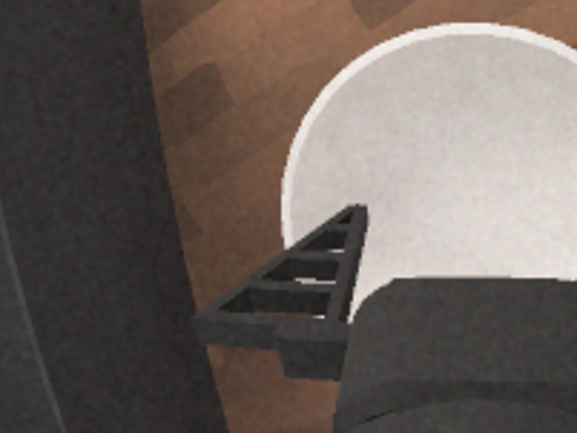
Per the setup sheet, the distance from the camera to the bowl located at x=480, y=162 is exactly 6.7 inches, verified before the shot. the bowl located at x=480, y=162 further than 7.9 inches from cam no
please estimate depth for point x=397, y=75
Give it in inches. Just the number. 6.4
